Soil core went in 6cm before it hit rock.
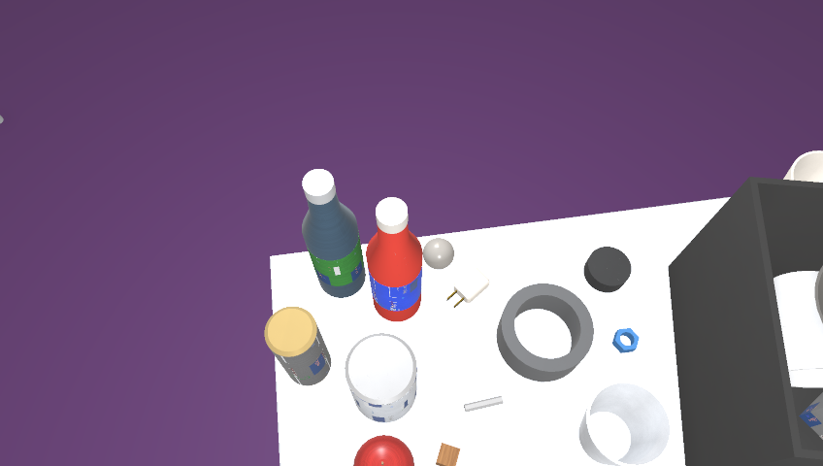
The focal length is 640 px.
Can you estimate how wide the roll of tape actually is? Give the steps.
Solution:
Distance ≈ 72.6 cm
Edge pixels: (502, 311), (587, 354)
Size in pixels = √((587 - 502)² + (354 - 311)²) = 95 px
True size = distance · size in pixels / focal length = 72.6 · 95 / 640 = 10.8 cm
